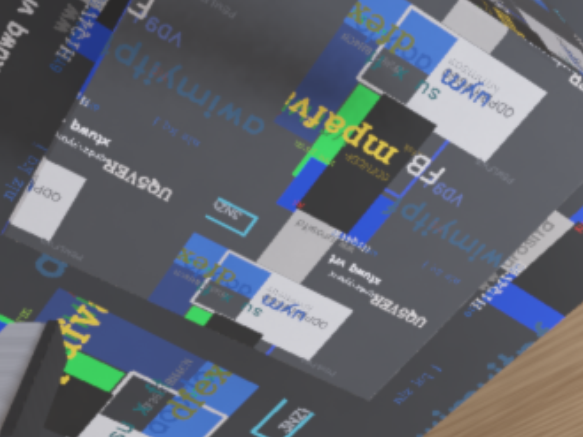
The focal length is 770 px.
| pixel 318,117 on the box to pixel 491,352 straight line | 15.4 cm. |
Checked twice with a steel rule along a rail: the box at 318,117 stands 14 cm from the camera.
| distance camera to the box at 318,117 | 14 cm. |
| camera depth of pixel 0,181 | 22.3 cm. |
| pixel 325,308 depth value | 16.7 cm. |
